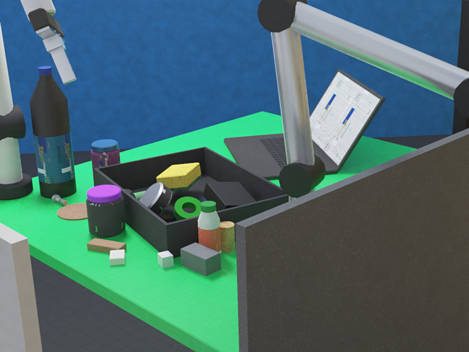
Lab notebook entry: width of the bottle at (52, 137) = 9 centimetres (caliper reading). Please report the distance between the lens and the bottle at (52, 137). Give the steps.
True size = 9.0 cm (from the question)
Endpoints: (33, 134), (70, 130)
Size in the image = √((70 - 33)² + (134 - 130)²) = 37 px
Focal length ≈ 780 px
Depth = focal length × true size / size in the image = 780 × 9.0 / 37 = 189.7 cm
